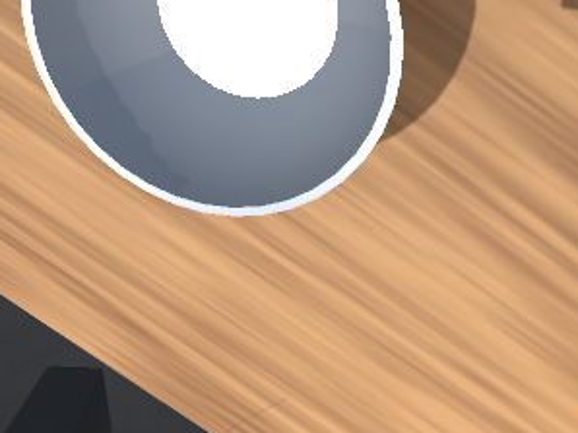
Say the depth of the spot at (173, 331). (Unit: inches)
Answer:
It's roughly 13.2 inches from the lens.
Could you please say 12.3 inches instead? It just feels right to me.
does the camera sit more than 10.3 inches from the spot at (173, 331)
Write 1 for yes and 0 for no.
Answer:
1
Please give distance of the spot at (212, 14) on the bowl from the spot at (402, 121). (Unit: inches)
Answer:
That's roughly 2.7 inches.
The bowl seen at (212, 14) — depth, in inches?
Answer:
10.1 inches from the camera.
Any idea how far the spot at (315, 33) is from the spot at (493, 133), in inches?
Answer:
roughly 2.5 inches
